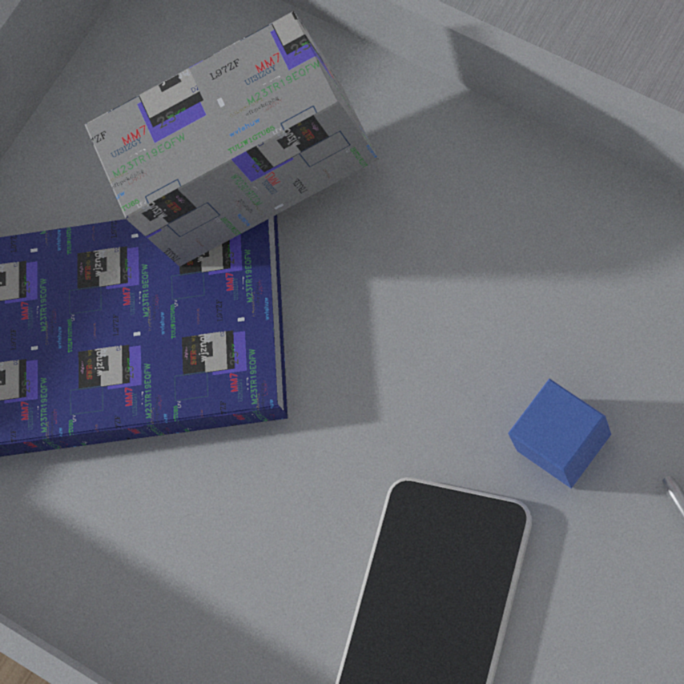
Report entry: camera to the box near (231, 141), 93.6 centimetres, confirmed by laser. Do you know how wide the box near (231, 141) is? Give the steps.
Distance ≈ 93.6 cm, as given
Edge pixels: (118, 202), (340, 82)
Size in the image = √((340 − 118)² + (202 − 82)²) = 252 px
Focal length ≈ 1830 px
Real size = distance × size in the image ÷ focal length = 93.6 × 252 ÷ 1830 = 12.9 cm
